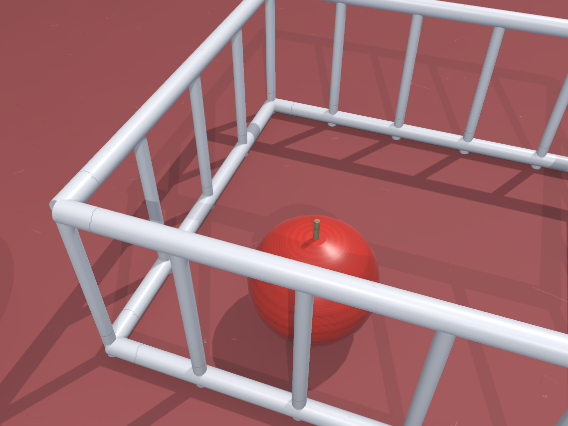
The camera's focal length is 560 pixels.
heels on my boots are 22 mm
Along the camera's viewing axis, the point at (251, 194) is 340 mm out.
